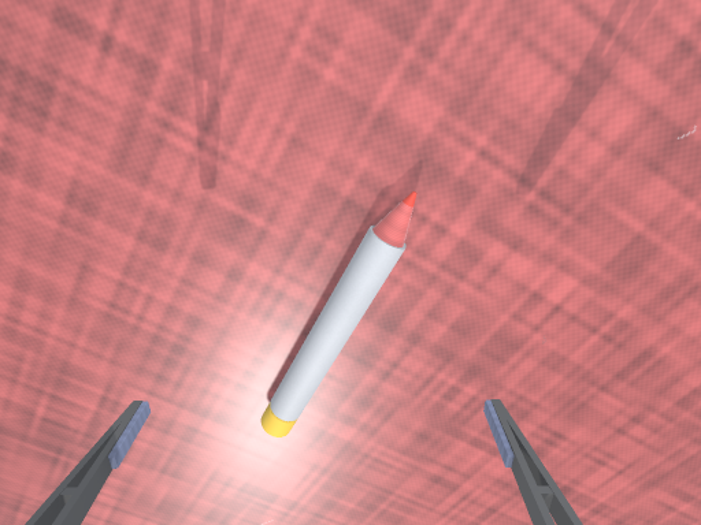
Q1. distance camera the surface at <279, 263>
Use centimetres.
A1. 14.7

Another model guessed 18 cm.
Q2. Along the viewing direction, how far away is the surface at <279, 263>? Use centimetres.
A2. 14.7

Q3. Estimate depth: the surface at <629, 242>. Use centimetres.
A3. 14.1

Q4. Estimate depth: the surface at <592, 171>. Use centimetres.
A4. 13

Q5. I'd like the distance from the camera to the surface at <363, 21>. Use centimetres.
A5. 11.3

